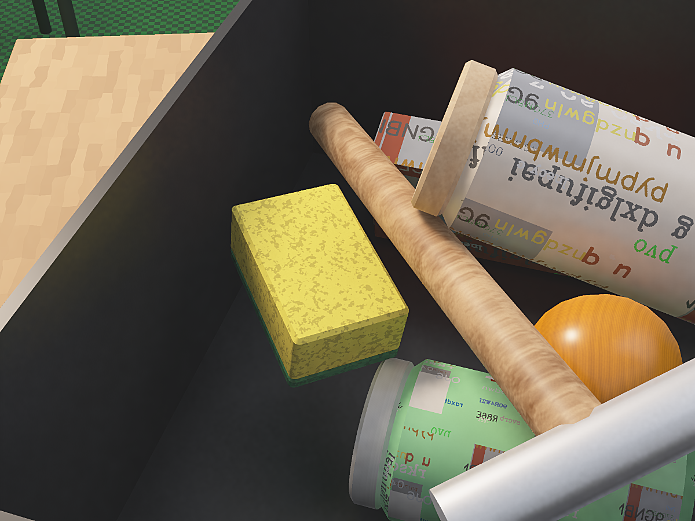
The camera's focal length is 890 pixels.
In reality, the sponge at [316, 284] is 64 mm wide.
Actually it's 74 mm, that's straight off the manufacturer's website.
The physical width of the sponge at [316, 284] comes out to 74 mm.
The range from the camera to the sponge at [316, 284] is 467 mm.
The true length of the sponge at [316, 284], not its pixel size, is 106 mm.
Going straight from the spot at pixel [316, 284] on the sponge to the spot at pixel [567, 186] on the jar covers 137 mm.
